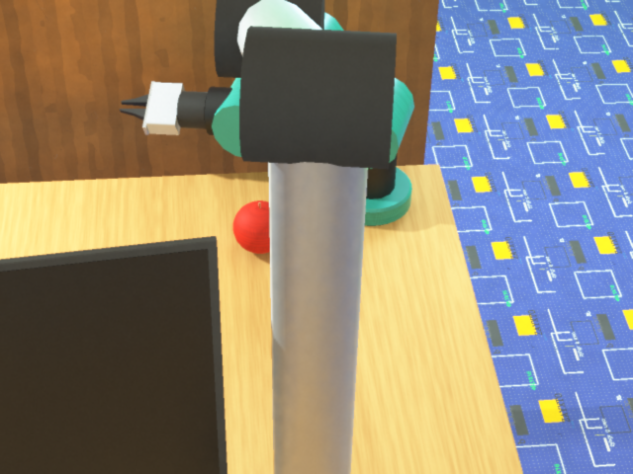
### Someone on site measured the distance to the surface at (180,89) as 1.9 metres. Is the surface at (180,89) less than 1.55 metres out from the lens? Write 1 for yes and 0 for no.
0

